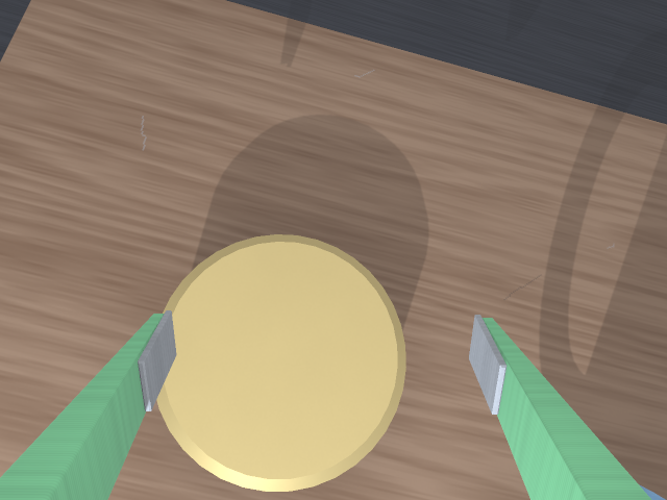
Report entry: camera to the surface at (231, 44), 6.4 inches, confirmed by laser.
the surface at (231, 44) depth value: 6.4 inches
